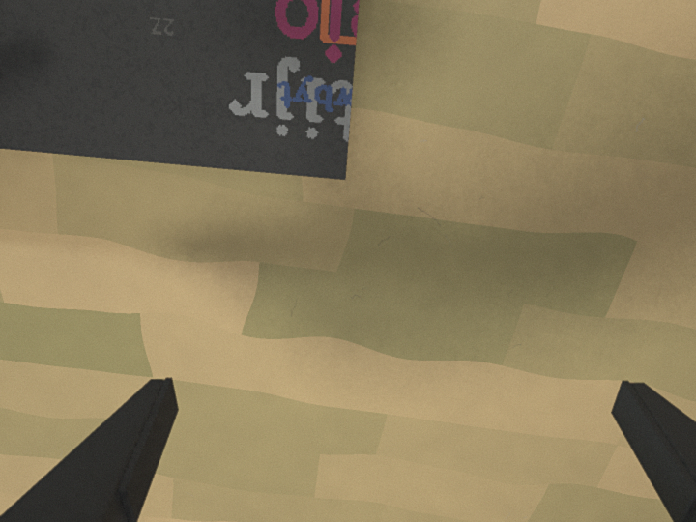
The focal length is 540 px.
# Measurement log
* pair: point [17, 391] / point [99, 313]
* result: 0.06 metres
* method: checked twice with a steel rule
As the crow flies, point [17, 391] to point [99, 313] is 0.06 metres.
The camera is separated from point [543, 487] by 0.233 metres.
